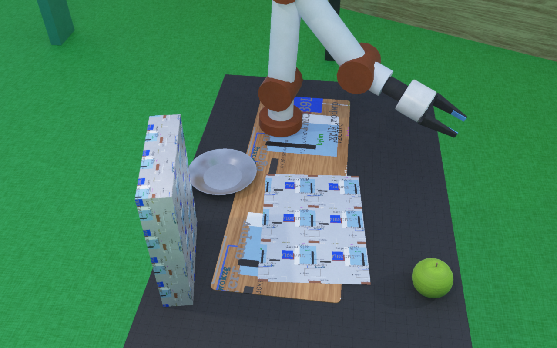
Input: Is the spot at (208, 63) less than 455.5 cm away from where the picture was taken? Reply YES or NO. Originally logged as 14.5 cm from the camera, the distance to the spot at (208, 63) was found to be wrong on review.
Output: YES.
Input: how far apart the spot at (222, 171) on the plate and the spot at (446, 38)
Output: About 288.4 cm.
